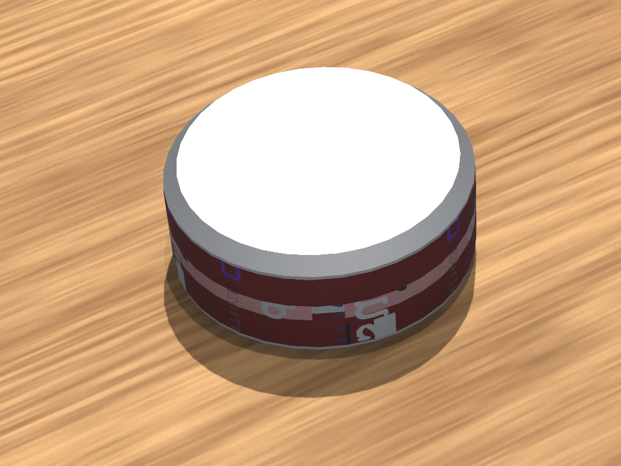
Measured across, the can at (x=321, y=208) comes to 83 millimeters.
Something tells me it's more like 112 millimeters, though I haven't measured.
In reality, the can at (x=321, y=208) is 83 millimeters wide.
